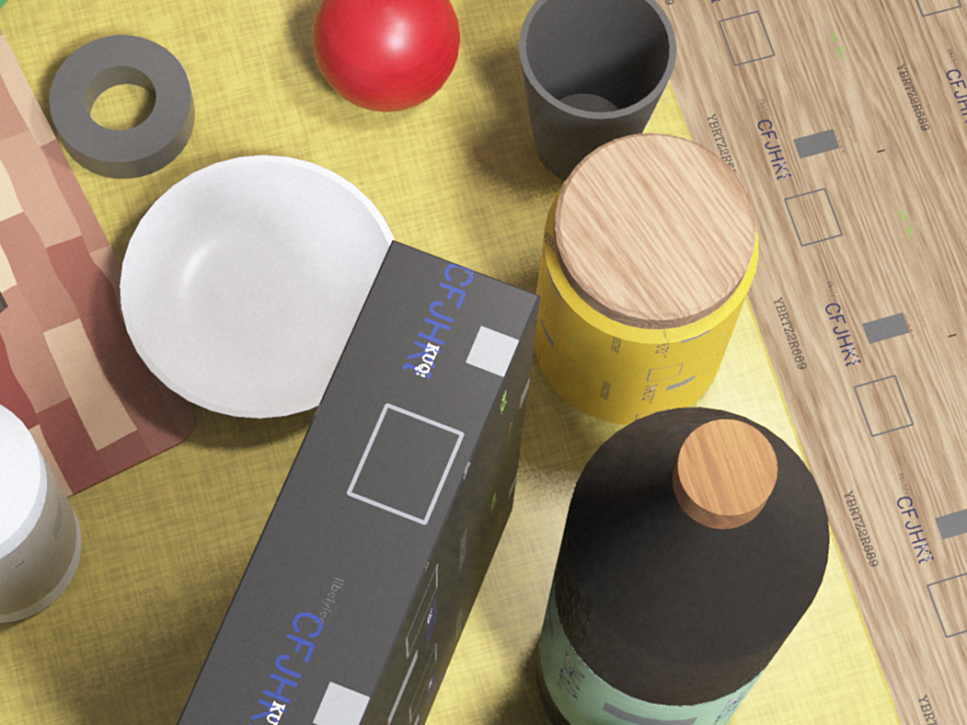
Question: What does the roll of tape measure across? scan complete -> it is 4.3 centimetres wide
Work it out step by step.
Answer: True size = 4.3 cm (given)
There's nothing to calculate: the width is 4.3 cm.
